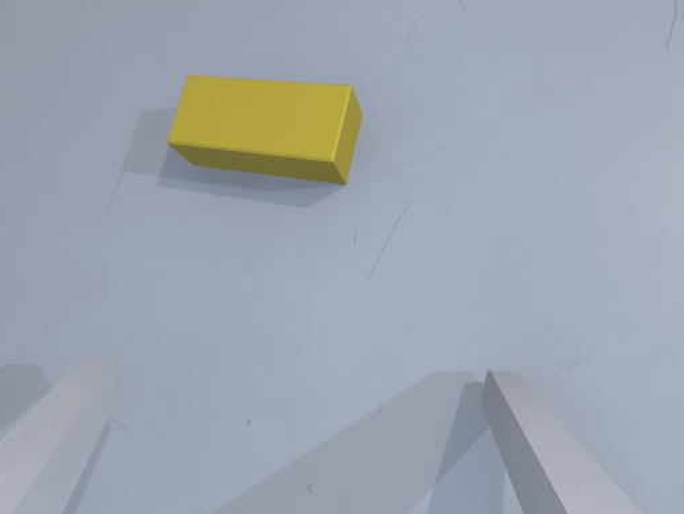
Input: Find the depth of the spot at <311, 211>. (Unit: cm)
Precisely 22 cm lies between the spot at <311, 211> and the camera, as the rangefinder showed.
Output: 22 cm.
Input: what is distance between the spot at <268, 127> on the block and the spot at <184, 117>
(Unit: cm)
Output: 4 cm.
